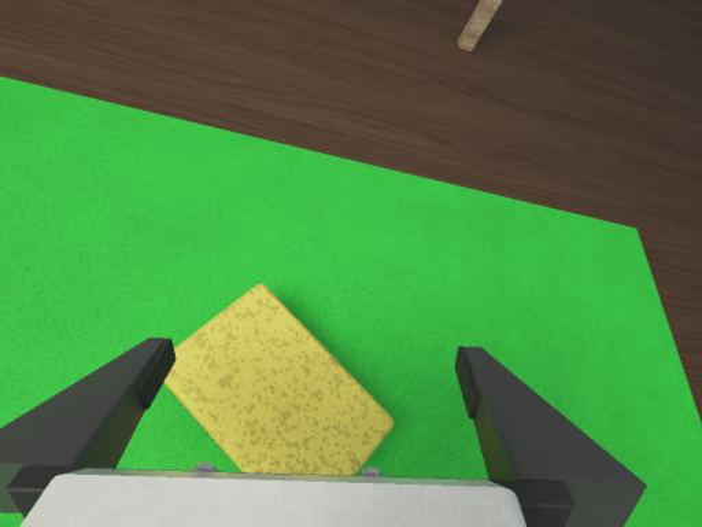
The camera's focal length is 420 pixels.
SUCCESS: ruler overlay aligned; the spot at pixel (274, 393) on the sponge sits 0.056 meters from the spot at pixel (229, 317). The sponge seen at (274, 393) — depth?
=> 0.259 meters.
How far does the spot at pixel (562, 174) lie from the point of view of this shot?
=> 1.748 meters.
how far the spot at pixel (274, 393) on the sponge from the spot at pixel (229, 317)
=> 0.056 meters.
